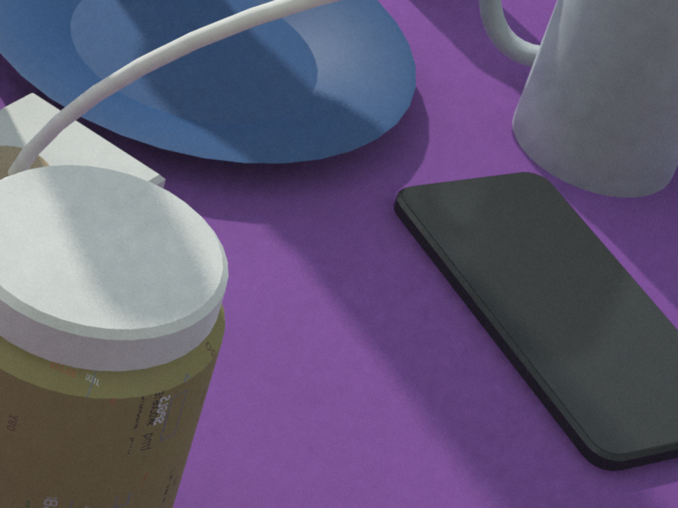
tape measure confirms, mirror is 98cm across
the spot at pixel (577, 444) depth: 73cm
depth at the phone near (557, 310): 78cm
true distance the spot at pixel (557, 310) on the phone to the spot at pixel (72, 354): 30cm
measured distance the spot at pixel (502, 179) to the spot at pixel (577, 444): 15cm
